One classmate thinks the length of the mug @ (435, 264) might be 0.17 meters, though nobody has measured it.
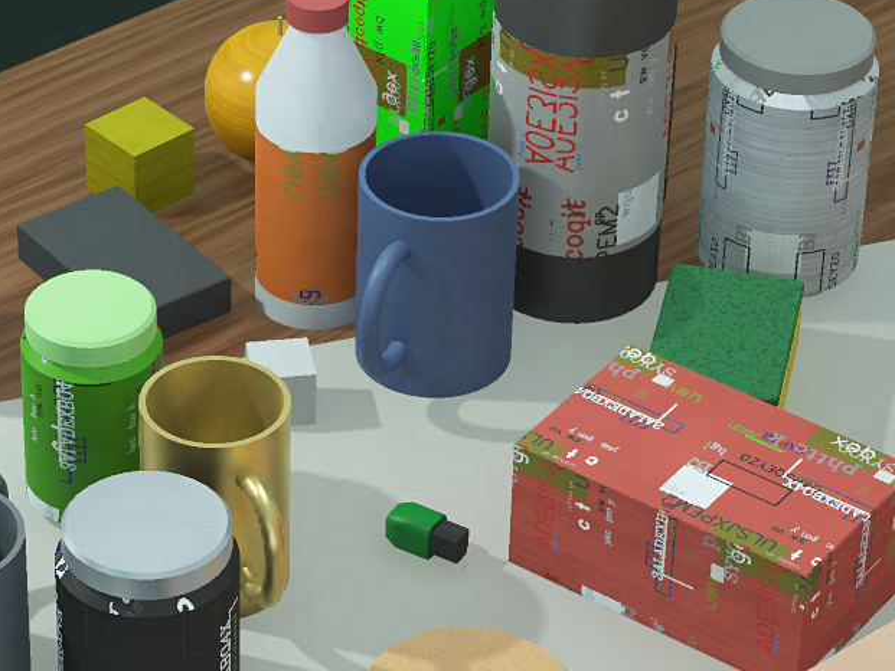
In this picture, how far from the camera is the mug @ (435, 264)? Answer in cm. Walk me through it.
True size ≈ 12.8 cm
Edges: (429, 396), (441, 131)
Size in the image = √((441 − 429)² + (396 − 131)²) = 265 px
Focal length ≈ 3940 px
Depth = focal length × true size ÷ size in the image = 3940 × 12.8 ÷ 265 = 190.3 cm
